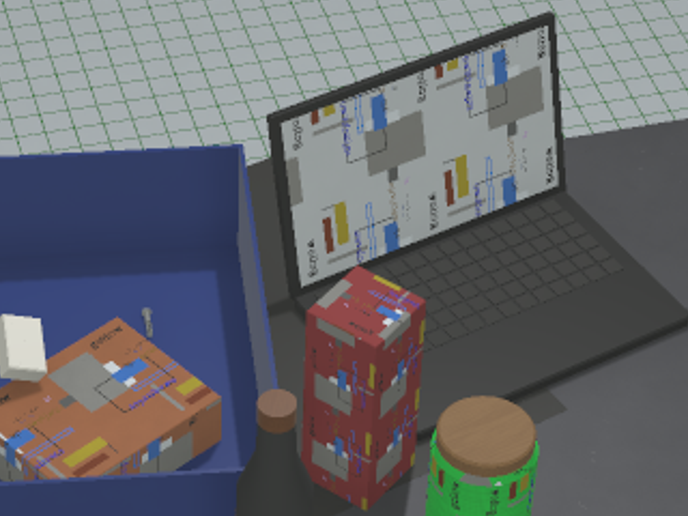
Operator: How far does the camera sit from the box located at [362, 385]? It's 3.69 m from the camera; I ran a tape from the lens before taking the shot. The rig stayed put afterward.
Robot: 3.69 m
